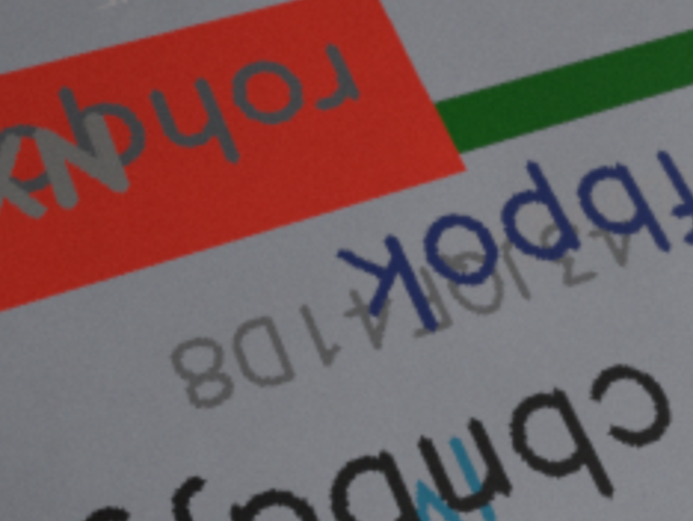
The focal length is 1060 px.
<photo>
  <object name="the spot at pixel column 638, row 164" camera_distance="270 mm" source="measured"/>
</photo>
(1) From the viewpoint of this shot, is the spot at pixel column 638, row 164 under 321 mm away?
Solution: Yes
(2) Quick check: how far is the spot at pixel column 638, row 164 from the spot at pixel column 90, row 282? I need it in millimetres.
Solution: 136 mm
